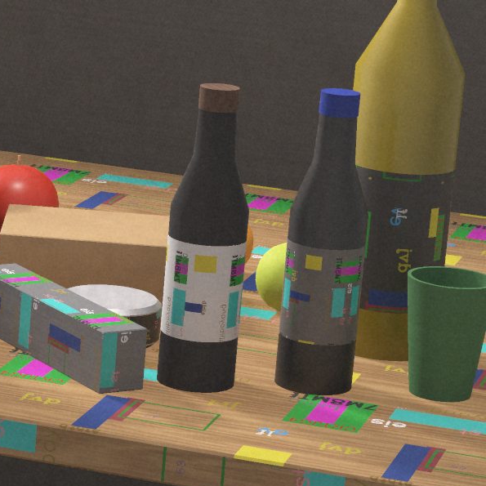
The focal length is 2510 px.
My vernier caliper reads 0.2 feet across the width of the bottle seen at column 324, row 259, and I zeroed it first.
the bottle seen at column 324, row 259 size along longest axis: 0.8 feet.
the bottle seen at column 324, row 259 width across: 0.2 feet.
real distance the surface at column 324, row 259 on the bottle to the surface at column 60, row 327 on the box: 0.7 feet.
